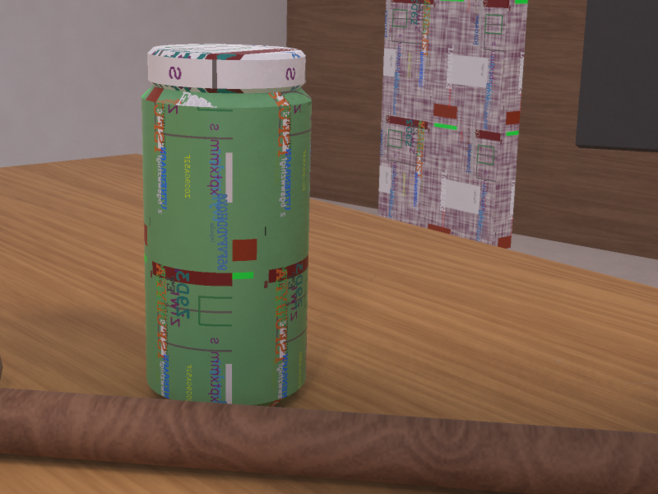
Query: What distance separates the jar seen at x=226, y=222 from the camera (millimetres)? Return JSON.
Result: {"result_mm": 422}
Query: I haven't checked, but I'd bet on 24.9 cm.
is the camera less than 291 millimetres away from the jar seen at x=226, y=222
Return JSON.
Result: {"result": false}
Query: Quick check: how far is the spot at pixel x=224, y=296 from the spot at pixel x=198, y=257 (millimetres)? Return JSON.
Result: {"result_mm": 19}
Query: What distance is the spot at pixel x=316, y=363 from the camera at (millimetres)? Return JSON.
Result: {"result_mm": 511}
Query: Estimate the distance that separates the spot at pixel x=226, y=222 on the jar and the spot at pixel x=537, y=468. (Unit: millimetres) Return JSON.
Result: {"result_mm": 152}
